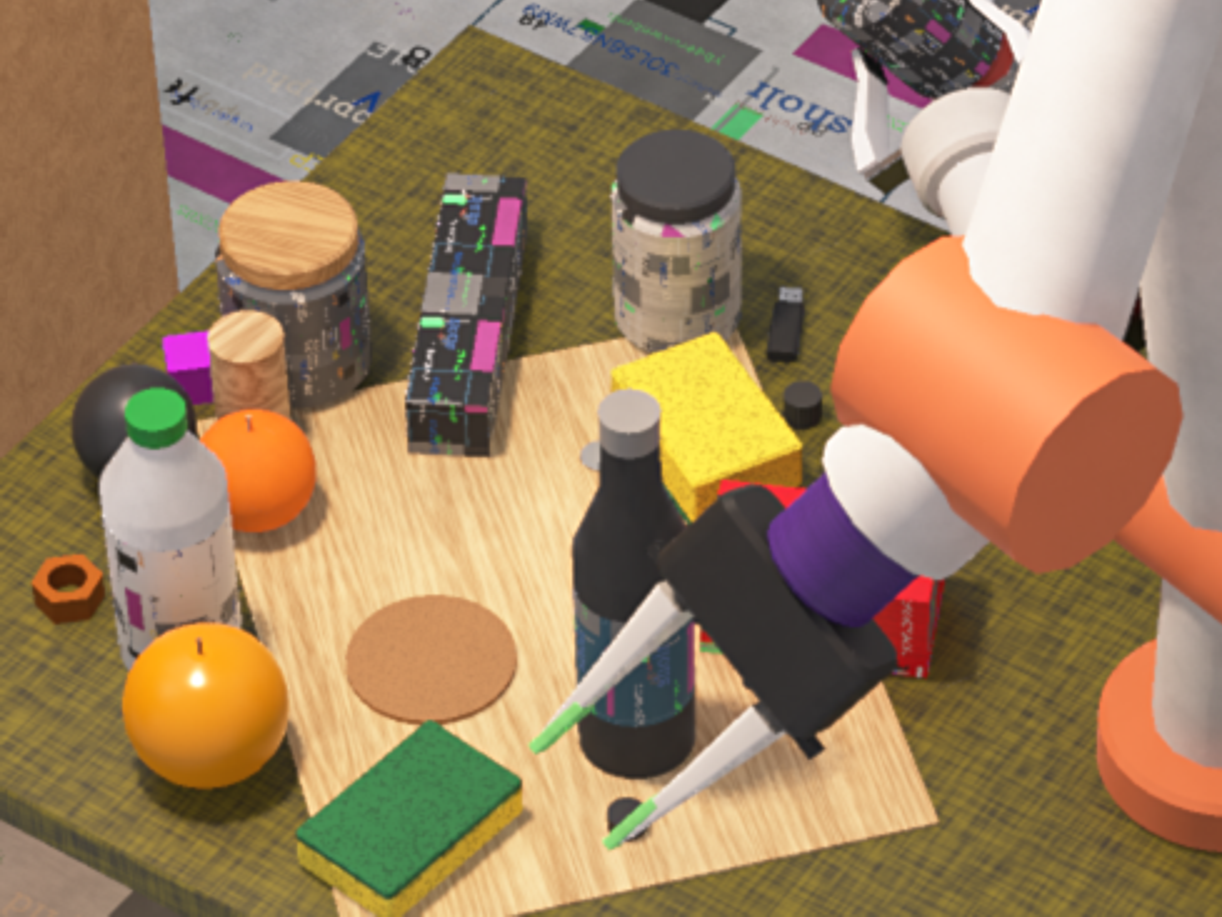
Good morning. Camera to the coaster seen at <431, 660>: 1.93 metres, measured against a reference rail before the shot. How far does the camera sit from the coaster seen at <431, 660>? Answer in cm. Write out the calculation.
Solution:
Distance from the camera ≈ 193.0 cm (from the question)
So the depth is 193.0 cm.
